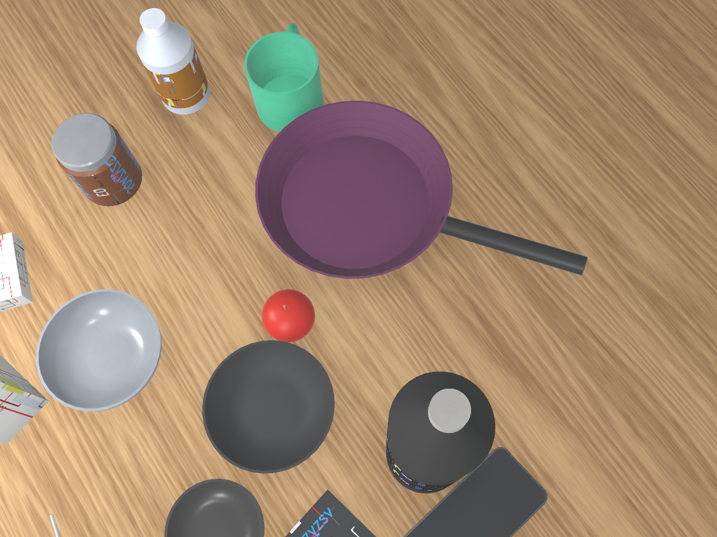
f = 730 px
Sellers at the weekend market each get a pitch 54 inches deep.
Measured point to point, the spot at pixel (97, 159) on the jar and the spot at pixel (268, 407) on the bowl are 13.6 inches apart.
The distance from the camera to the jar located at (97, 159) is 32.7 inches.
